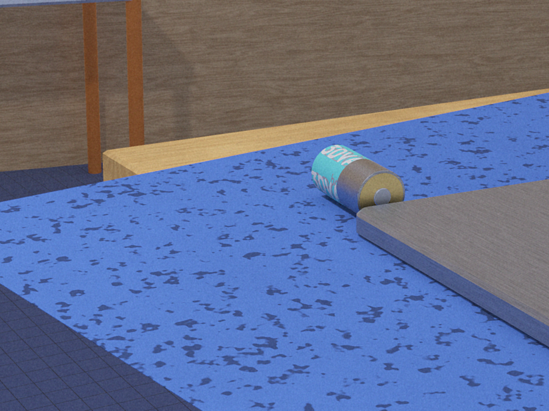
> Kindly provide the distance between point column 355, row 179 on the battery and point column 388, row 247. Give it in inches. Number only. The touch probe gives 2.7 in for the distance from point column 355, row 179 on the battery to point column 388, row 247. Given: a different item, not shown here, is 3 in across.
2.7
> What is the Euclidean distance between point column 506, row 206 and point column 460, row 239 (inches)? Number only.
2.8
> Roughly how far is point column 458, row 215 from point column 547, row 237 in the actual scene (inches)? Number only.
2.4
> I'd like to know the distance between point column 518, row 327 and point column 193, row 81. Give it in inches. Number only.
129.7
